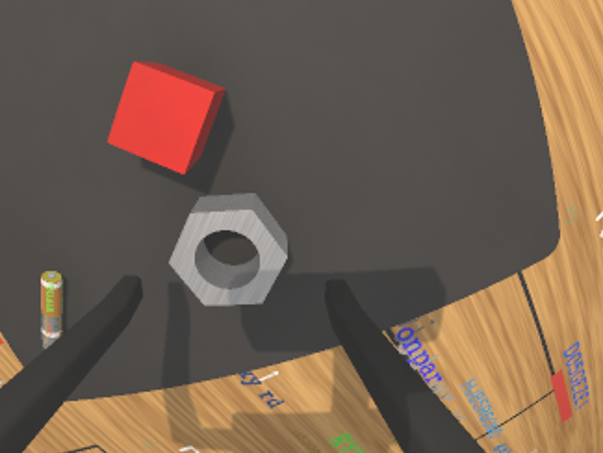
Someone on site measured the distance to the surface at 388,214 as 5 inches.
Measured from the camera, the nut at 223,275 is 5 inches away.
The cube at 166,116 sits 4 inches from the camera.
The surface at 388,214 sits 5 inches from the camera.
